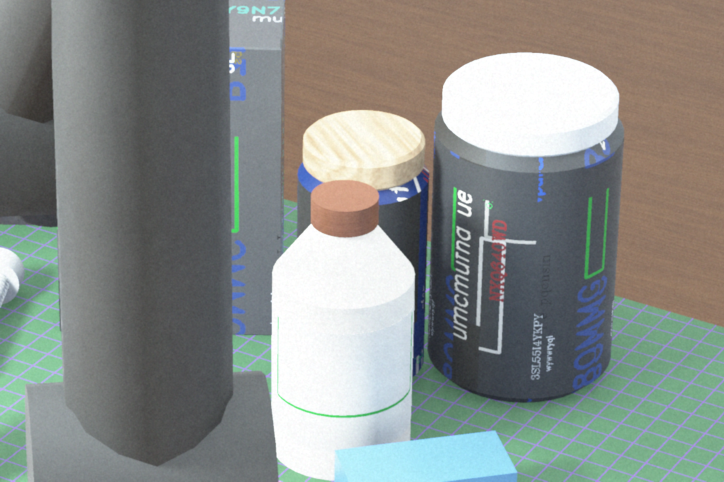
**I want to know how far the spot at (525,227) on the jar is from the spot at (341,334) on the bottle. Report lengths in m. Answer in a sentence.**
My estimate is 0.11 meters.

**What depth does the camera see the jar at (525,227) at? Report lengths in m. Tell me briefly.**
Approximately 1.55 meters.

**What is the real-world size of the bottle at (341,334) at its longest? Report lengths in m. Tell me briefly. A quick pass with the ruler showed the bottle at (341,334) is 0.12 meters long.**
0.12 meters end to end.

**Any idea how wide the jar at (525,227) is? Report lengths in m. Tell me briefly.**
0.09 meters

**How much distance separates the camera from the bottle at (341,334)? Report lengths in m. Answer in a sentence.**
The camera is 1.48 meters from the bottle at (341,334).

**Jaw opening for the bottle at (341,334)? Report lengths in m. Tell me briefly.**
0.06 meters

